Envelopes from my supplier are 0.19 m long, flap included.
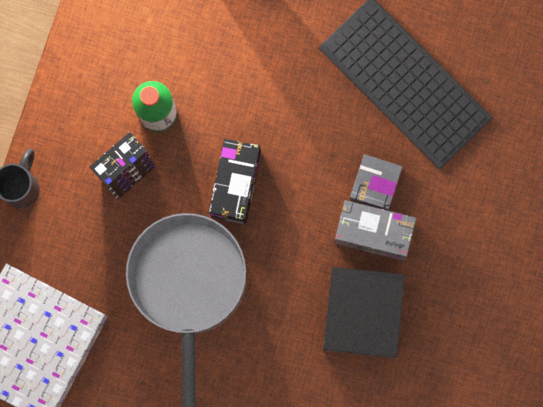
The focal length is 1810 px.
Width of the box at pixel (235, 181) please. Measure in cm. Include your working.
Depth ≈ 306.6 cm
Endpoints: (216, 177), (253, 185)
Size in pixels = sqrt((253 - 216)^2 + (185 - 177)^2) = 38 px
Real size = depth * size in pixels / focal length = 306.6 * 38 / 1810 = 6.4 cm
